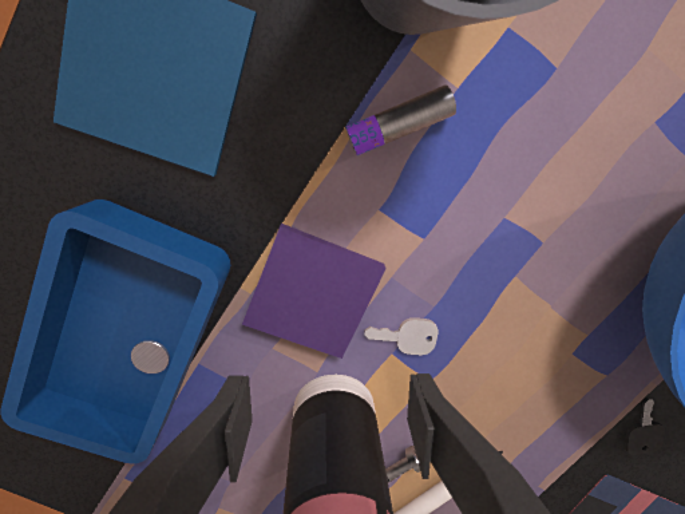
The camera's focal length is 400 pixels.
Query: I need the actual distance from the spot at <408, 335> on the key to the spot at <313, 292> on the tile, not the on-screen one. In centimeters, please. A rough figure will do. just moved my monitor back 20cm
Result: Looks like 6cm.
